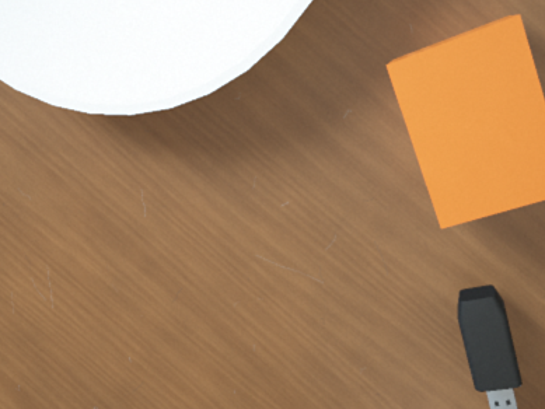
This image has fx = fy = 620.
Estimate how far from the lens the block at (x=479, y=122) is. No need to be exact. approximately 16 cm
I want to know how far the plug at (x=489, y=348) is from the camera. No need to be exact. approximately 19 cm
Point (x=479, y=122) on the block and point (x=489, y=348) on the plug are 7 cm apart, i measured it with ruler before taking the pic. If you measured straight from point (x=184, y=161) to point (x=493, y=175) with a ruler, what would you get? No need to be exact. approximately 10 cm
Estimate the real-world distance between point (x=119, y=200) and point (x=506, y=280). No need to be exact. approximately 13 cm
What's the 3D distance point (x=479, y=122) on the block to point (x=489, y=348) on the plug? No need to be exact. 7 cm
